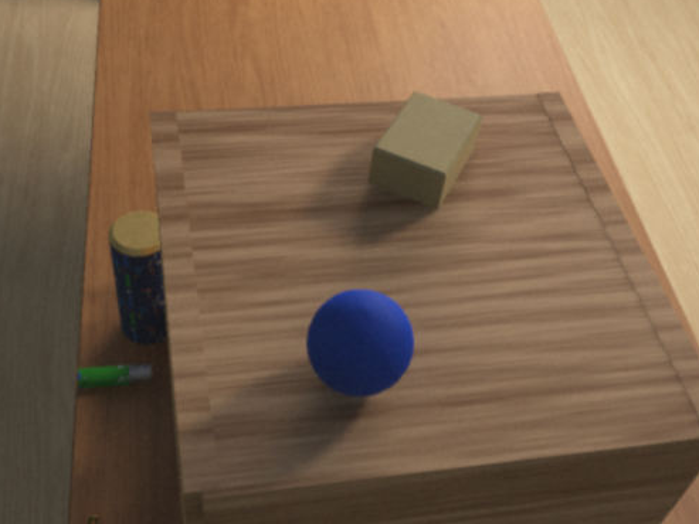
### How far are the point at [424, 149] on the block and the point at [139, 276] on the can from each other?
Roughly 377 millimeters.

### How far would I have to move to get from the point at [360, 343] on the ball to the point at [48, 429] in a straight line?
Roughly 1226 millimeters.

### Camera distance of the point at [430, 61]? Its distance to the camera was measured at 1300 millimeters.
1300 millimeters.

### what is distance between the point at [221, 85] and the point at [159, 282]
Roughly 429 millimeters.

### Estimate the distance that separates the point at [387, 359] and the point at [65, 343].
Roughly 1381 millimeters.

